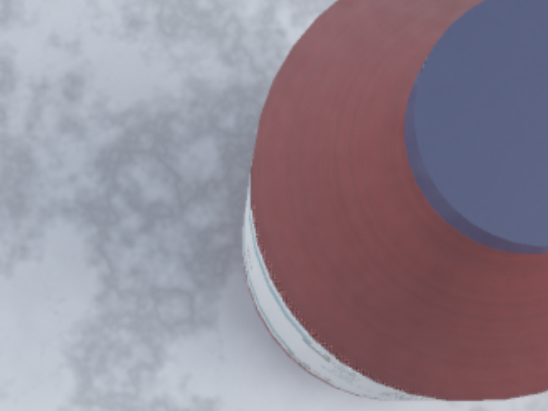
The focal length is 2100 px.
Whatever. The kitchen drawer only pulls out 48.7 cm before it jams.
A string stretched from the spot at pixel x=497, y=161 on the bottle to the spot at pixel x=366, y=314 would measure 5.4 cm.
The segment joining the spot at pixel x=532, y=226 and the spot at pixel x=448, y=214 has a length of 1.1 cm.
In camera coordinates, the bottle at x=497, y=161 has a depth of 24 cm.
